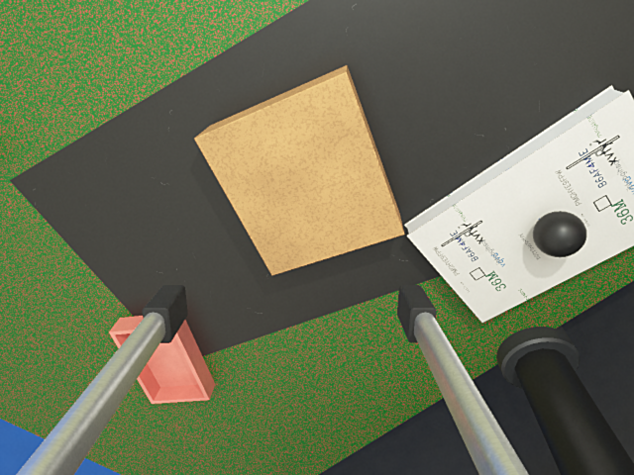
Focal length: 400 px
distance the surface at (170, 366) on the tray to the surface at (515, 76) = 54.4 cm
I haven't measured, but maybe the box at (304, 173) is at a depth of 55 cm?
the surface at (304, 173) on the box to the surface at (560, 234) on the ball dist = 23 cm
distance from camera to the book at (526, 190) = 36.7 cm
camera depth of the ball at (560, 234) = 34.5 cm
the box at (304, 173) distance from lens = 35.4 cm
